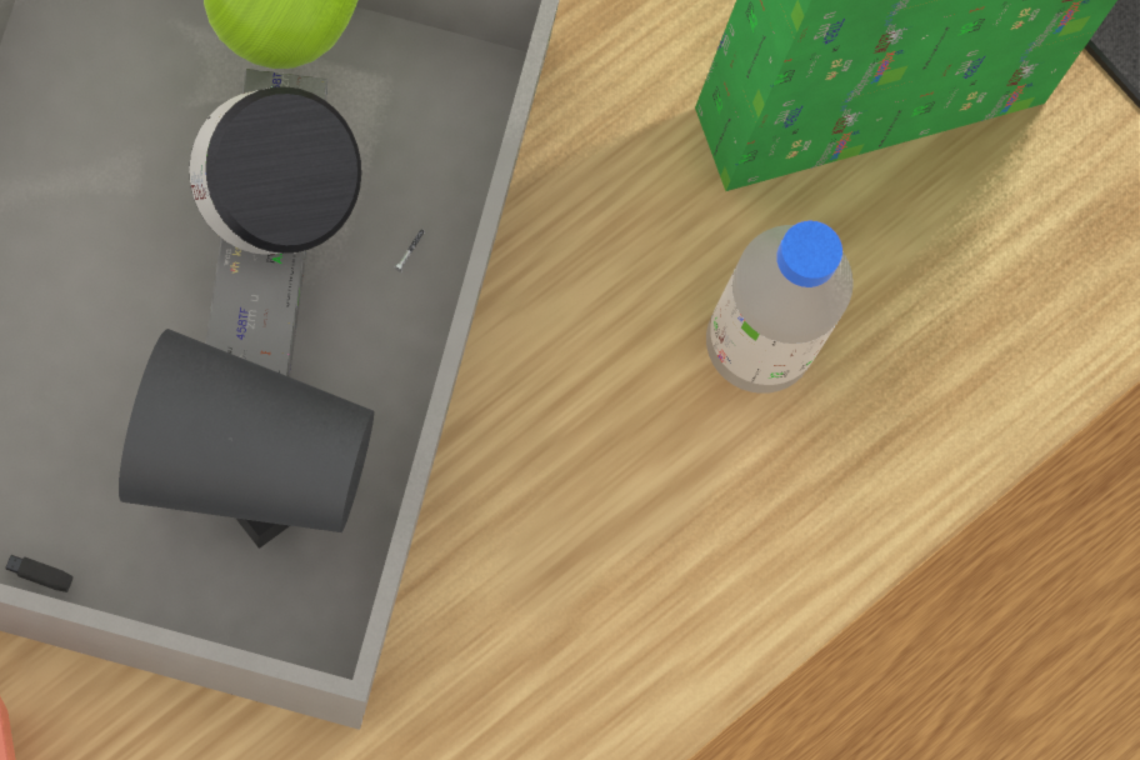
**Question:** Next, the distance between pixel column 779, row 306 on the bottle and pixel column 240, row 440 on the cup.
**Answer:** 0.28m

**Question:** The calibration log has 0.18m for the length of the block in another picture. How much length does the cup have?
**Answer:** 0.11m

